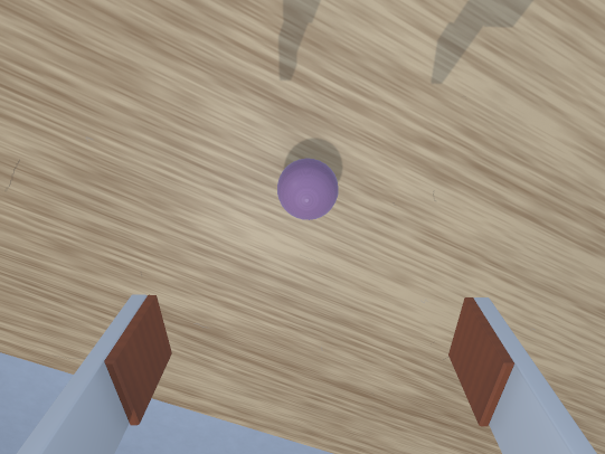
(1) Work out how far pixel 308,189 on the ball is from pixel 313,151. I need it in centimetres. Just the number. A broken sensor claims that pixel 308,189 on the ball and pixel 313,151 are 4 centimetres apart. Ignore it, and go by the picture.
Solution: 4.1
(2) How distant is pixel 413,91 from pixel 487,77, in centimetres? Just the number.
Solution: 4.5
